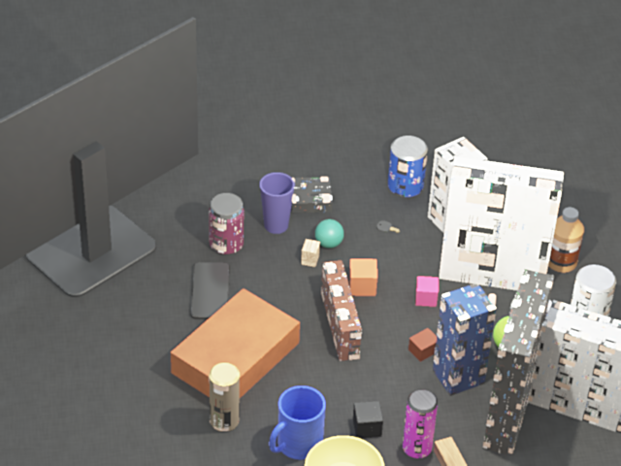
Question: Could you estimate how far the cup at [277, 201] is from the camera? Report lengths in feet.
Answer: 11.2

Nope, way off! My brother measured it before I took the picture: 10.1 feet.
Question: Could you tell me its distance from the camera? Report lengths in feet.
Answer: 10.1

